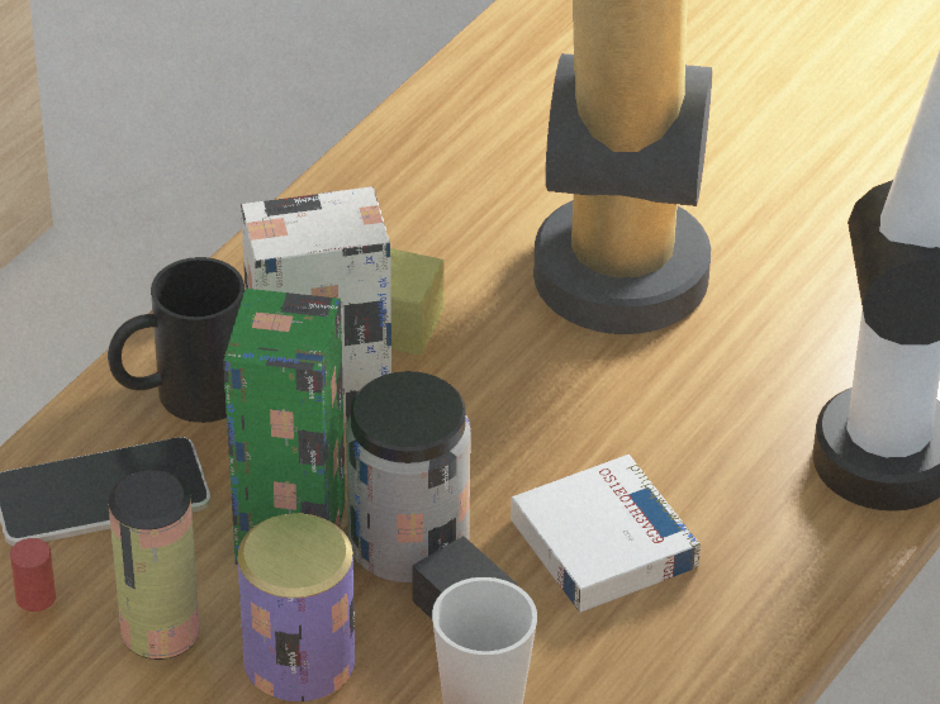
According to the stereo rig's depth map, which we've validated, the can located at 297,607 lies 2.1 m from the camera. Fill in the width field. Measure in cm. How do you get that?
Distance from the camera = 210.0 cm (your figure)
Opposite edges: (240, 609), (352, 607)
Size in pixels = √((352 - 240)² + (609 - 607)²) = 112 px
Focal length ≈ 3190 px
True size = distance from the camera × size in pixels / focal length = 210.0 × 112 / 3190 = 7.4 cm
